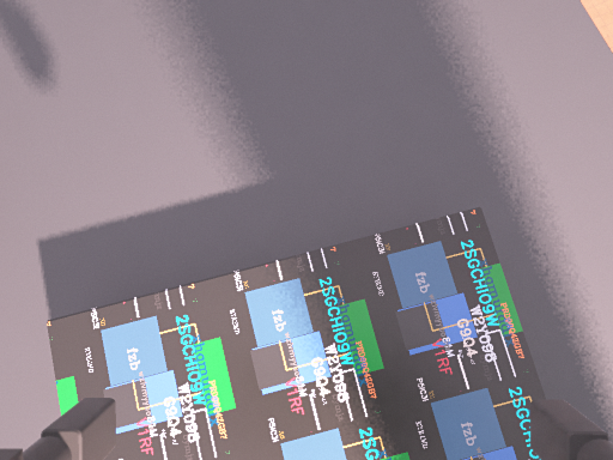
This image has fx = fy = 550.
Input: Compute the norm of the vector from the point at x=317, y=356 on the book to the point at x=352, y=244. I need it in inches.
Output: 2 in
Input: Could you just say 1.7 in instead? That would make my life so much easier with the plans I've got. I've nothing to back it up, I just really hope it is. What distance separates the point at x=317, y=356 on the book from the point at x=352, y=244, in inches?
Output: 2 in
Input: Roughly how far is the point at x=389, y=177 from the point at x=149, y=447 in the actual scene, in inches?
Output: 6.6 in
